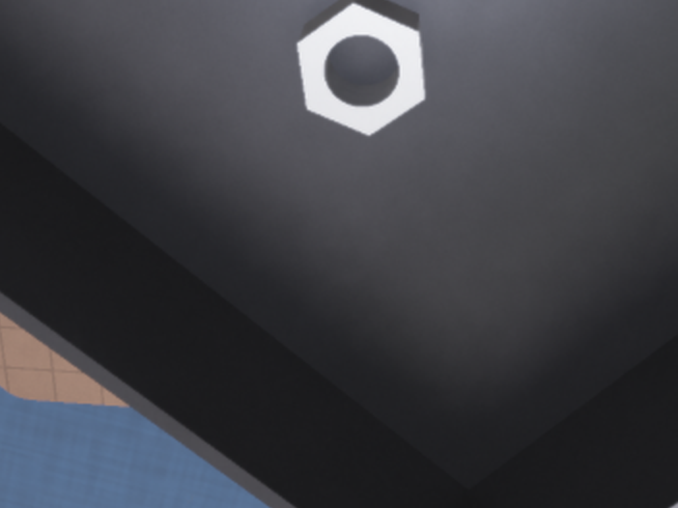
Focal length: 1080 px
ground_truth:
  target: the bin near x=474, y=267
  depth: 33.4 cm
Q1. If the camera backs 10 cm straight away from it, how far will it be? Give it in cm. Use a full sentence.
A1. It works out to 43.4 cm.

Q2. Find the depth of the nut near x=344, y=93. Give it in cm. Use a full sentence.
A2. Relative to the camera, the nut near x=344, y=93 sits at a depth of 29.8 cm.

